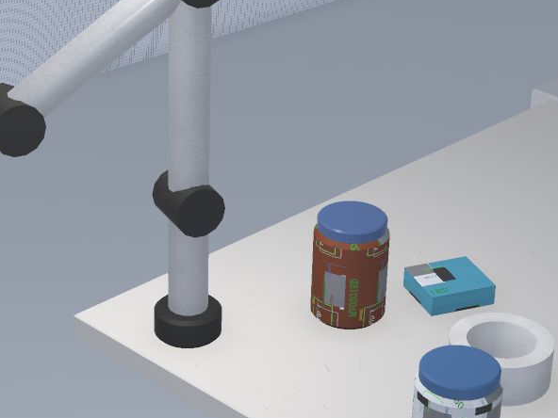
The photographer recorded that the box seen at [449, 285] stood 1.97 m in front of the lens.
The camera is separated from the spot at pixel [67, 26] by 4.65 m.
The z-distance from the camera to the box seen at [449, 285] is 1.97 m.
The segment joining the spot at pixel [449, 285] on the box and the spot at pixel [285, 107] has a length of 2.69 m.
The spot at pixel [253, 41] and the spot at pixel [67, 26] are 0.63 m apart.
